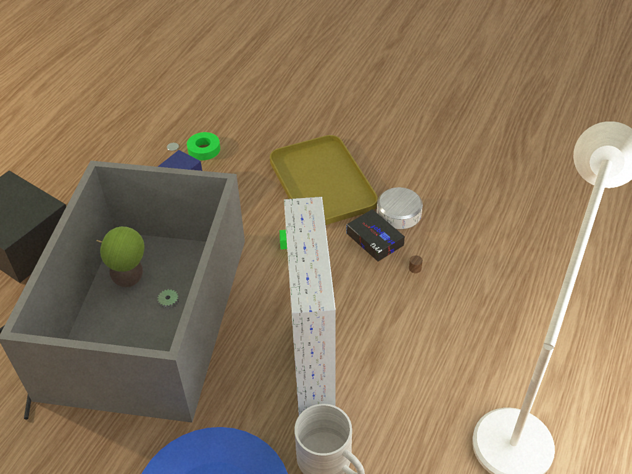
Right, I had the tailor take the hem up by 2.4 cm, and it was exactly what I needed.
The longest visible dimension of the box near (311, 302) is 29.6 cm.
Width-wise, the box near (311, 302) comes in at 5.4 cm.
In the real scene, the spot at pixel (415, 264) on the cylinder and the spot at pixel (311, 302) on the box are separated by 44.1 cm, point to point.
